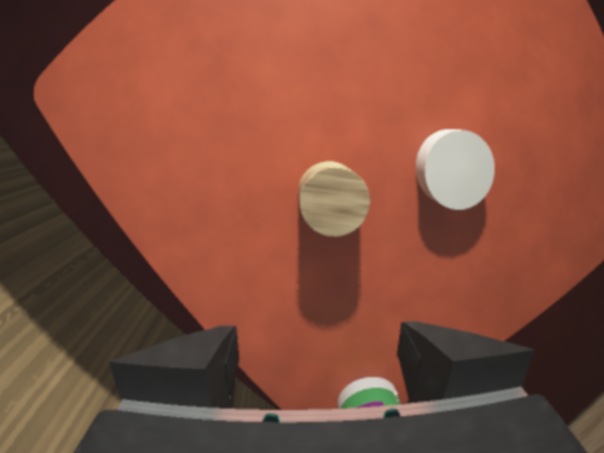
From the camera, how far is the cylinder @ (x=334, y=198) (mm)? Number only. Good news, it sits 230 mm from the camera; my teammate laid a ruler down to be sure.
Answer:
230
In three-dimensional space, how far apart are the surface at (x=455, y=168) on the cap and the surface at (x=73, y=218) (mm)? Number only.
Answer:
307
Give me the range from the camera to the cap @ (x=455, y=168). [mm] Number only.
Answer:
245
